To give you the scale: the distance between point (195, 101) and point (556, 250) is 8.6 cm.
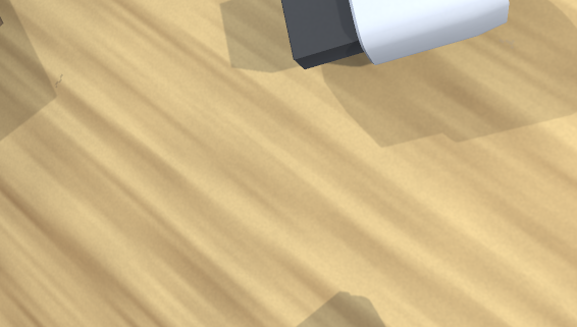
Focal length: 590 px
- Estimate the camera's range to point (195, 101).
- Approx. 14.3 cm
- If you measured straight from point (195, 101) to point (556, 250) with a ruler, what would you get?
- 8.6 cm
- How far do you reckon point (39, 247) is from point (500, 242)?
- Approx. 11.2 cm
